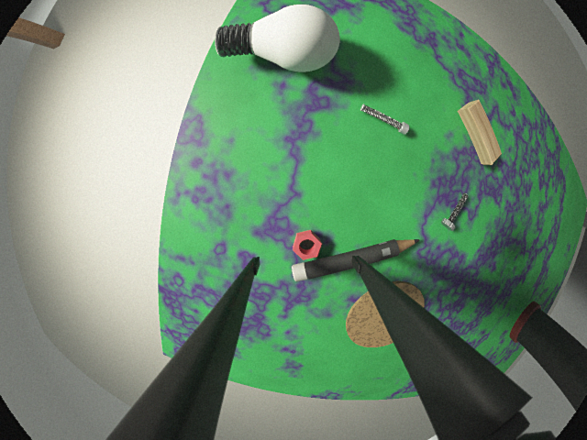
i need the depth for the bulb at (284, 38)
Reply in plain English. The distance from the camera to the bulb at (284, 38) is 9.2 cm.
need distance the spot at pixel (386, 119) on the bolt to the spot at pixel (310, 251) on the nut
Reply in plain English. Straight-line distance, the spot at pixel (386, 119) on the bolt to the spot at pixel (310, 251) on the nut: 11.9 cm.
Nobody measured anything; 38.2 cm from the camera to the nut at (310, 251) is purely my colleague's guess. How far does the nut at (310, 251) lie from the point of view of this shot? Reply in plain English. Along the camera's viewing axis, the nut at (310, 251) is 16.5 cm out.
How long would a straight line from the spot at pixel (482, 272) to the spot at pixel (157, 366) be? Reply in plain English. A straight line from the spot at pixel (482, 272) to the spot at pixel (157, 366) would be 236.4 cm long.
